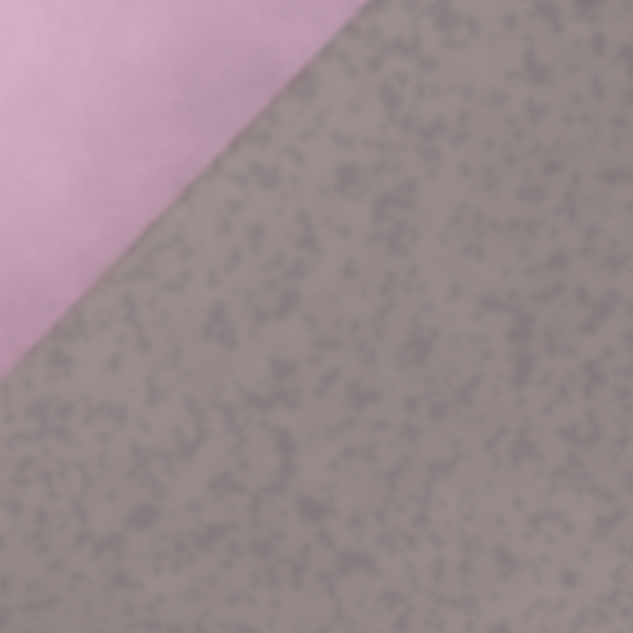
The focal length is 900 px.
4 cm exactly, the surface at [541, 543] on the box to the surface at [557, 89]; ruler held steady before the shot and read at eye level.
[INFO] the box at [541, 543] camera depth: 8 cm
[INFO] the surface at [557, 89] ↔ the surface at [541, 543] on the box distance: 4 cm
